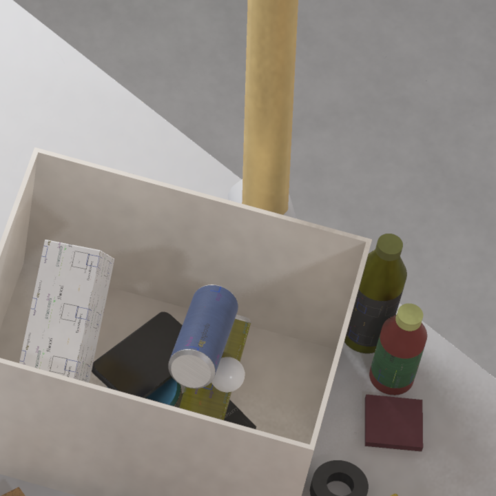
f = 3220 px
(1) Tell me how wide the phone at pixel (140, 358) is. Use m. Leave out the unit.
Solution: 0.07
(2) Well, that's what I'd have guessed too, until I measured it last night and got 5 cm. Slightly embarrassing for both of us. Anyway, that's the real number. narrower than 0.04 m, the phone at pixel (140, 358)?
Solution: no
